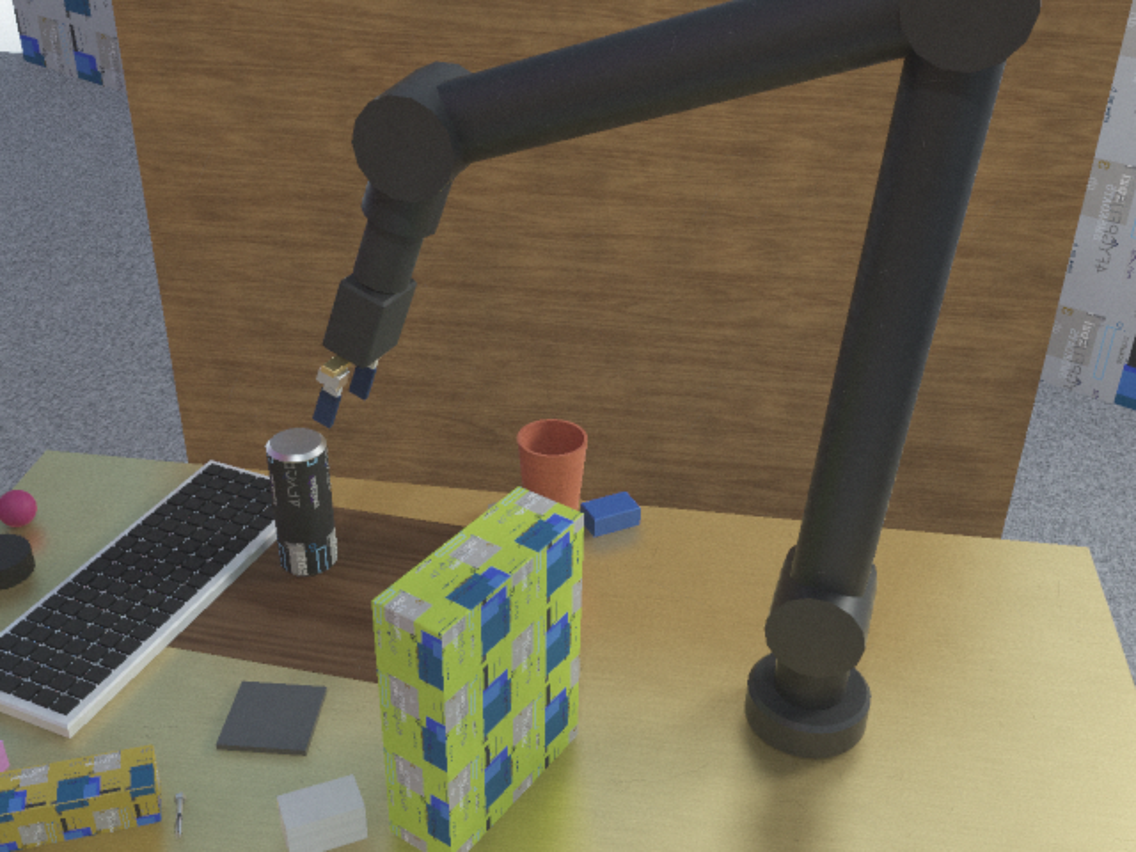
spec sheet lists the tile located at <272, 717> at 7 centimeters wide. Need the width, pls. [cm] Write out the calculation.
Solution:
True size ≈ 7.0 cm, as given
Answer: 7.0 cm
